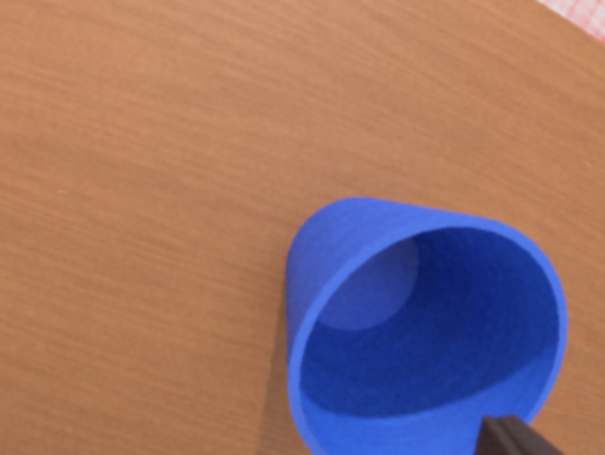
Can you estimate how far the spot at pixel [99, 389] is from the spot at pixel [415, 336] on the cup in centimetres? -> 13.9 cm
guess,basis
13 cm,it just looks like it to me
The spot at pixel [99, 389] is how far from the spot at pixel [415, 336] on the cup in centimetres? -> 13.9 cm
